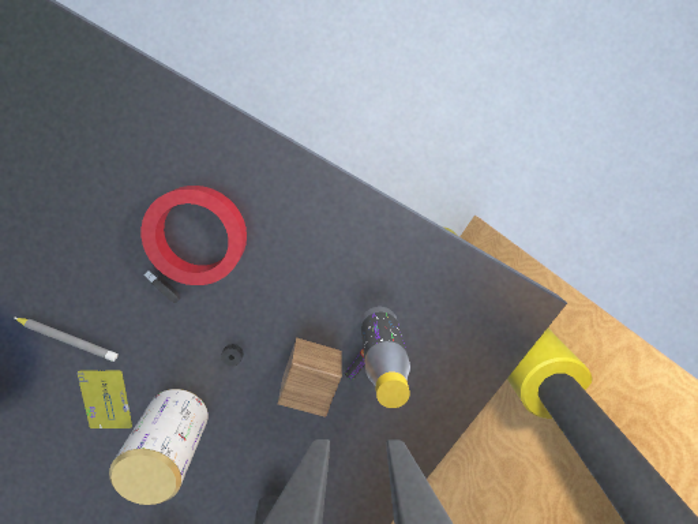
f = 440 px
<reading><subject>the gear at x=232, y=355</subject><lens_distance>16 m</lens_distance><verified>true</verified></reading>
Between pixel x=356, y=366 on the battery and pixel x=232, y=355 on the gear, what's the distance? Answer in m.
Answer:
0.152 m
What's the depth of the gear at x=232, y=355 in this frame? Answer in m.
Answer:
16 m can't be right. It looks like about 0.532 m.
